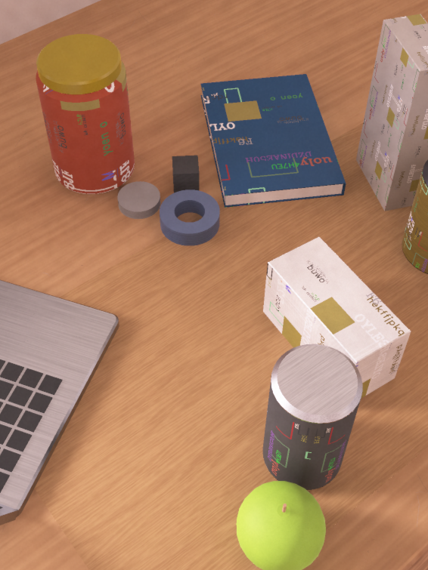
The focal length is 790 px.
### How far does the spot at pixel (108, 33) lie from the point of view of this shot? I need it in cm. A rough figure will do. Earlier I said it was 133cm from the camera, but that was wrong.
Approx. 104cm

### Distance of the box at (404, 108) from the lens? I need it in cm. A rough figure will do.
Approx. 74cm

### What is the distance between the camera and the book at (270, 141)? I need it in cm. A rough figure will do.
Approx. 88cm

